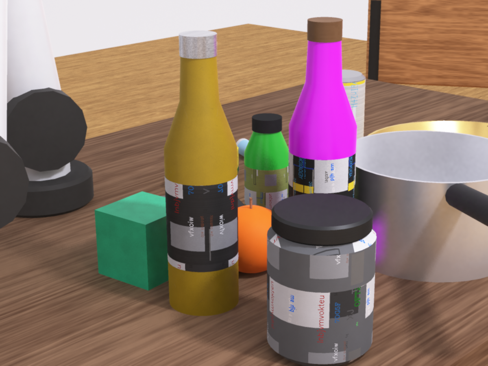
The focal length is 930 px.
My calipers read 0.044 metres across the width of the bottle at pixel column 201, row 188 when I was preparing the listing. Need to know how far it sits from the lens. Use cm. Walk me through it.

True span: about 4.4 cm, as given
Endpoints: (164, 174), (237, 172)
Span in the image = sqrt((237 - 164)^2 + (174 - 172)^2) = 73 px
Depth = focal length * true span / span in the image = 930 * 4.4 / 73 = 56.1 cm
